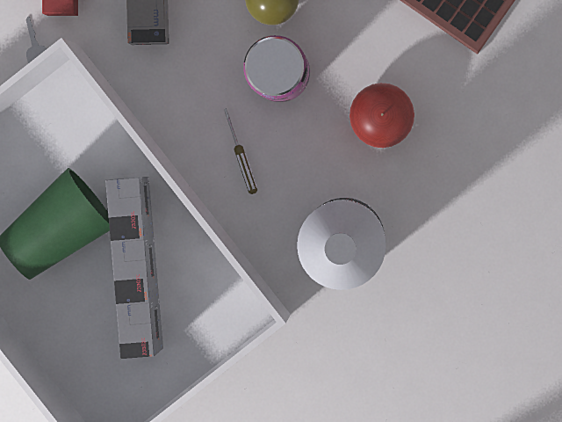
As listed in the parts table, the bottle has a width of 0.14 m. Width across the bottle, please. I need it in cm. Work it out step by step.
Physical size = 14.0 cm (your figure)
Answer: 14.0 cm
